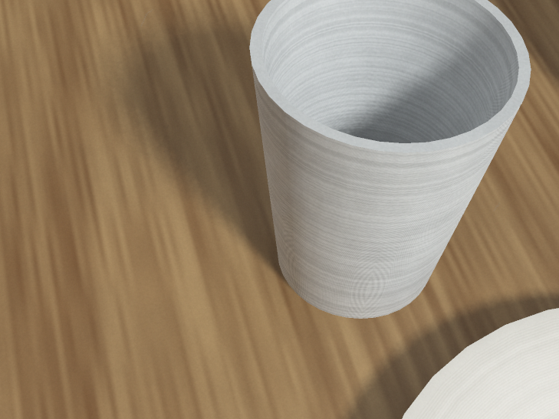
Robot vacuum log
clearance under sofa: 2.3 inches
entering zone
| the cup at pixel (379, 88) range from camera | 11.4 inches |
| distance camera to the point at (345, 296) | 11.1 inches |
